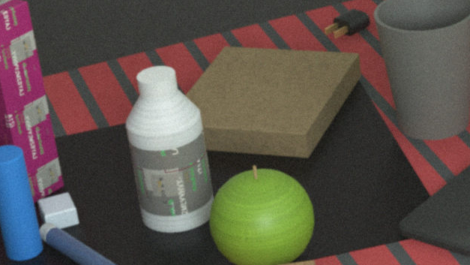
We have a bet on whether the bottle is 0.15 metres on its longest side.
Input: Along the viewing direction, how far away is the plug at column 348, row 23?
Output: 1.63 metres.
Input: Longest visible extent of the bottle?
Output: 0.13 metres.
